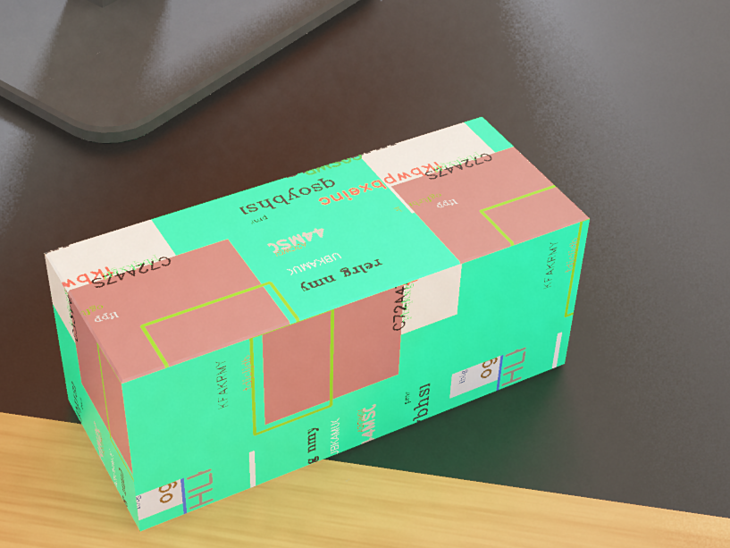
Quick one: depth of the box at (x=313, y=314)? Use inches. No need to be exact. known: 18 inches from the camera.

18 inches

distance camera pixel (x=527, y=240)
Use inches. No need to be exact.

19 inches

